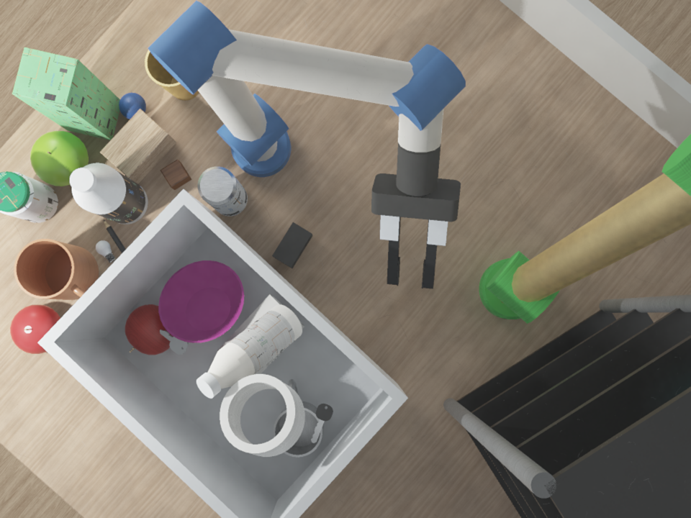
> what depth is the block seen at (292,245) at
about 121.9 cm
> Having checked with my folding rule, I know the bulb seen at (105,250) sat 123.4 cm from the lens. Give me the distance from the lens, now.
123.4 cm
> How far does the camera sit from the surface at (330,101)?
about 126.8 cm
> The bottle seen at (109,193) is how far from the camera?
about 109.1 cm
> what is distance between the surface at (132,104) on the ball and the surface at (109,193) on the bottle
about 19.7 cm
